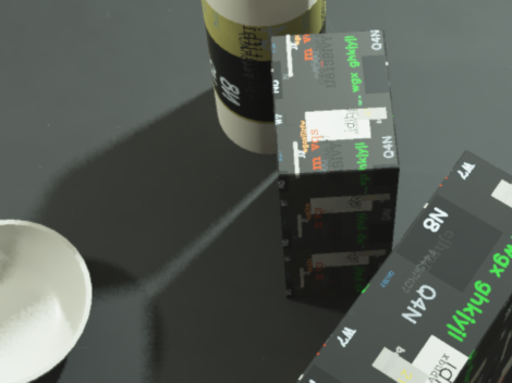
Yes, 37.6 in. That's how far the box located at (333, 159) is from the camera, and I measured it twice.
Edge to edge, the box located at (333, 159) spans 3.5 in.
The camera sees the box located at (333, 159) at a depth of 37.6 in.
